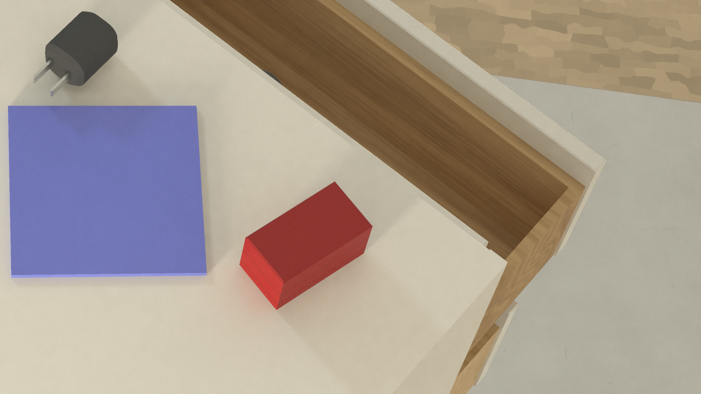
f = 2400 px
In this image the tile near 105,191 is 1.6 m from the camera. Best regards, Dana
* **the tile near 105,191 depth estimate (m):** 1.6
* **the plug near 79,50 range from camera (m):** 1.62
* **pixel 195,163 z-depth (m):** 1.62
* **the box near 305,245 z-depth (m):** 1.56
